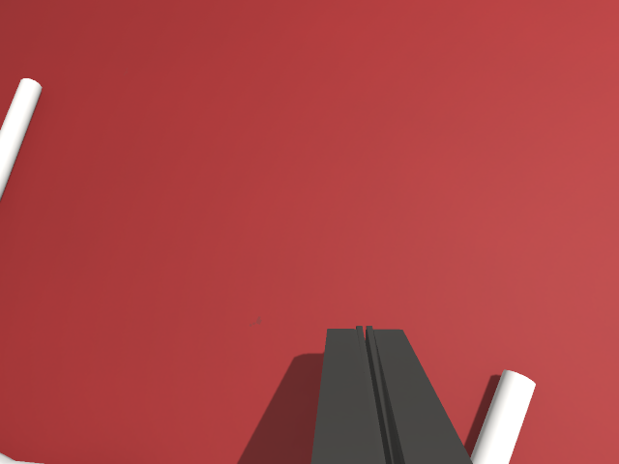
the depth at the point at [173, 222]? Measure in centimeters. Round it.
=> 12 cm
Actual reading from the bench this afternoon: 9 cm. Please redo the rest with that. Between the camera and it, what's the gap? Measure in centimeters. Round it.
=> 9 cm
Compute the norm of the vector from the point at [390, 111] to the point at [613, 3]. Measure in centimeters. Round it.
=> 6 cm
